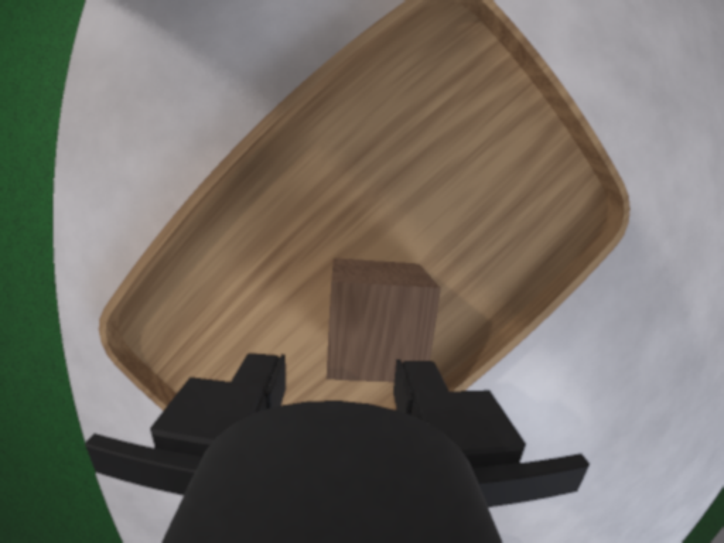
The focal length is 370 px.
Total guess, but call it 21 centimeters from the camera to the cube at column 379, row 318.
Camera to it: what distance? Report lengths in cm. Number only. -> 15.3
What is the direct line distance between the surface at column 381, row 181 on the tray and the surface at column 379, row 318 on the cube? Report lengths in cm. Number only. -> 7.1
